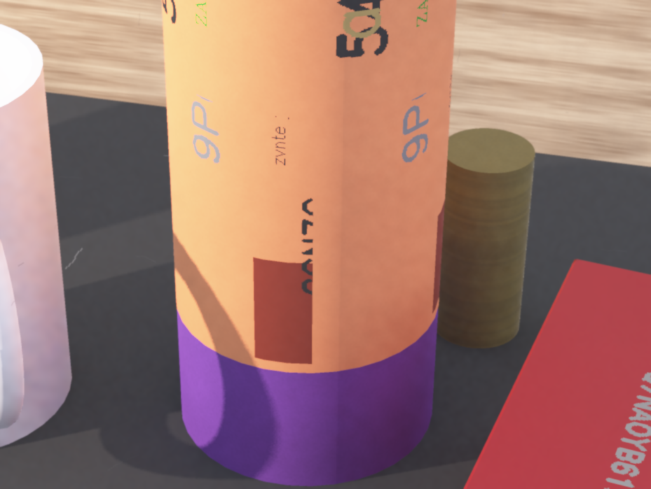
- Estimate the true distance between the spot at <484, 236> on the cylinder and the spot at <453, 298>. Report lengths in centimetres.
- 2.6 cm
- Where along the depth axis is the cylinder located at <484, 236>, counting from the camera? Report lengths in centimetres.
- 48.7 cm
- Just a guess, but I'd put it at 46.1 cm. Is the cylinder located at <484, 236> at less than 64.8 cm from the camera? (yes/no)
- Yes
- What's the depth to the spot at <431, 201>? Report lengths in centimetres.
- 42.5 cm
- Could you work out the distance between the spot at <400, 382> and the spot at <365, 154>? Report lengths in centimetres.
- 7.8 cm
